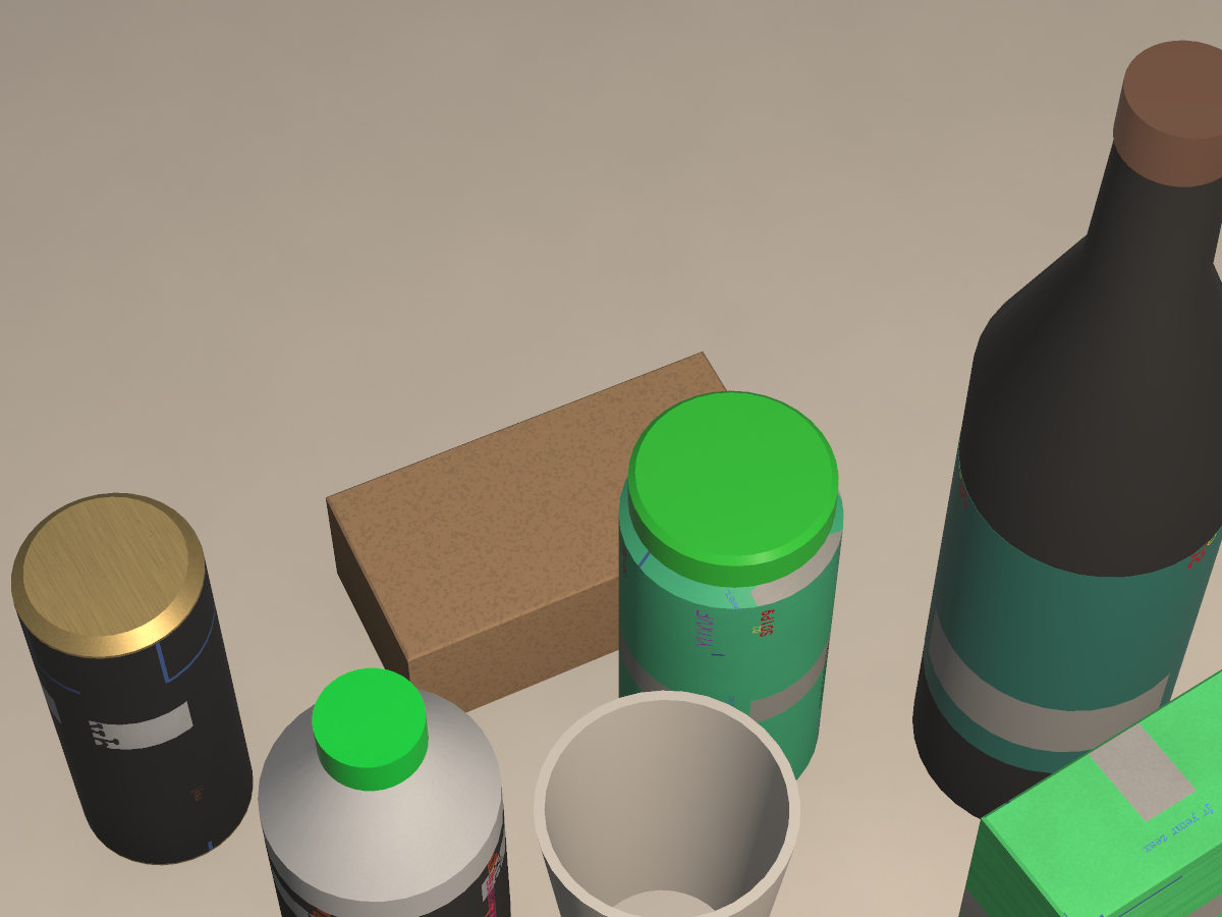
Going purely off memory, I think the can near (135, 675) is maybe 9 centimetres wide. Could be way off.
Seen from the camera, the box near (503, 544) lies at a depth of 89 centimetres.
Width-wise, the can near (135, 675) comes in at 5 centimetres.
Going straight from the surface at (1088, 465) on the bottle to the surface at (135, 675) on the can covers 26 centimetres.
